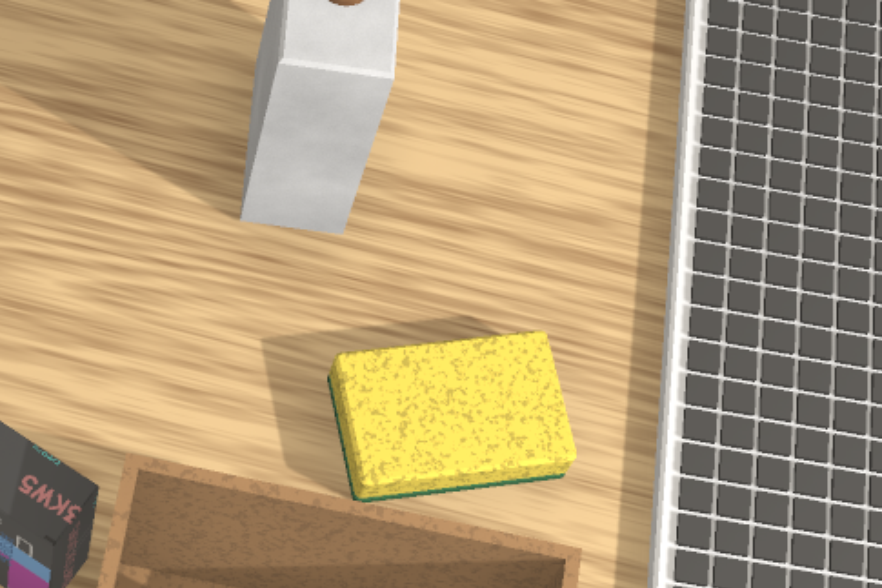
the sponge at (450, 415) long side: 0.11 m.
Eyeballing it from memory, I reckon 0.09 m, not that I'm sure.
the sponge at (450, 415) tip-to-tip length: 0.11 m.
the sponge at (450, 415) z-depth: 1.09 m.
